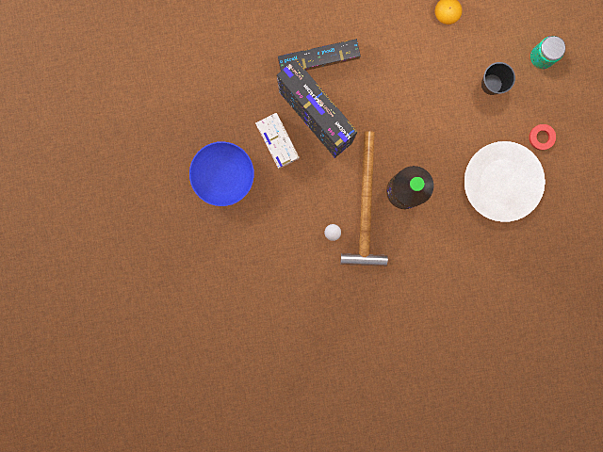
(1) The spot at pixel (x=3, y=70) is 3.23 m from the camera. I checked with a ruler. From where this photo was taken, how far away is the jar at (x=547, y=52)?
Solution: 3.08 m from the camera.
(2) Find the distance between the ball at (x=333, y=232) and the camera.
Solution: 3.17 m from the camera.
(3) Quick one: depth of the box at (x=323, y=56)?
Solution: It's 3.18 m away.
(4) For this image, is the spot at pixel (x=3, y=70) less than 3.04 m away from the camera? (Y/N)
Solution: N.
